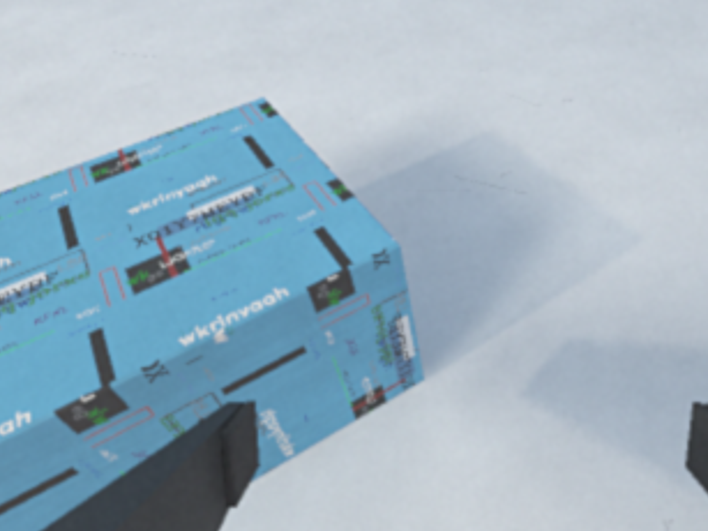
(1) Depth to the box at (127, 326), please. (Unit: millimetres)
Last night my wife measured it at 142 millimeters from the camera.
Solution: It's 142 millimeters away.
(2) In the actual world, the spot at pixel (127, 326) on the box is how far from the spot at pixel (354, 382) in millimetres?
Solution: Straight line: 64 millimeters.
